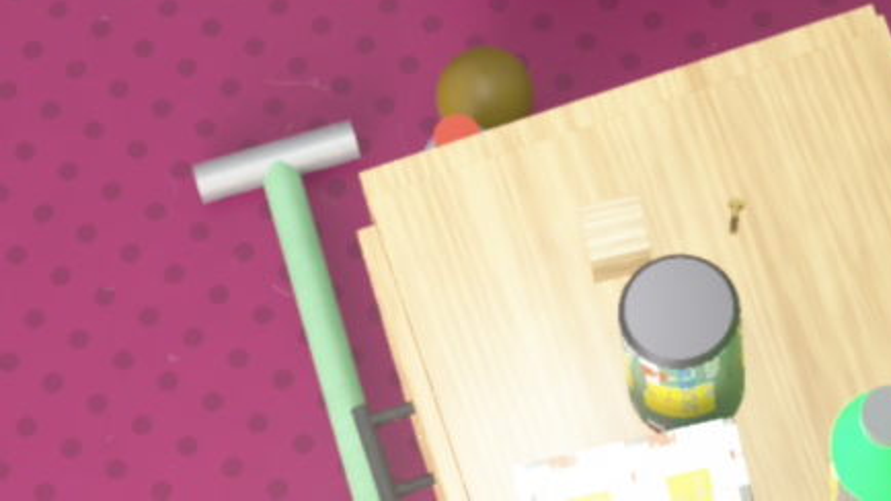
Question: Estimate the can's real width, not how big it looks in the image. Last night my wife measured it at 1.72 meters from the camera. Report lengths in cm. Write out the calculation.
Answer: Distance ≈ 172.0 cm (given)
Opposite edges: (622, 349), (742, 333)
Apparent size = √((742 − 622)² + (349 − 333)²) = 121 px
Focal length ≈ 3960 px
Real size = distance × apparent size / focal length = 172.0 × 121 / 3960 = 5.3 cm
